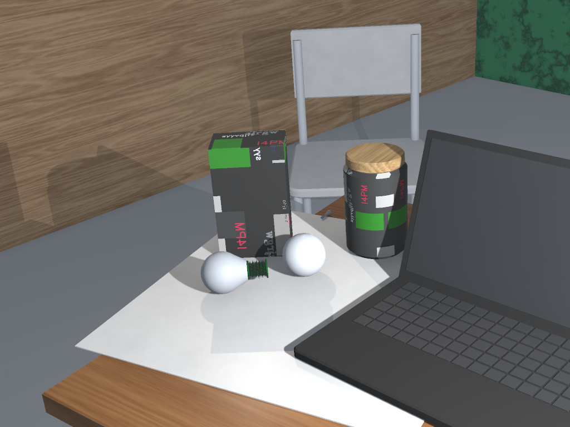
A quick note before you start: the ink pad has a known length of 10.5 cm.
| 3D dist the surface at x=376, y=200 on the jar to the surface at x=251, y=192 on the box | 16.5 cm |
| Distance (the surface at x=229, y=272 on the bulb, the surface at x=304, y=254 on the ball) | 9.8 cm |
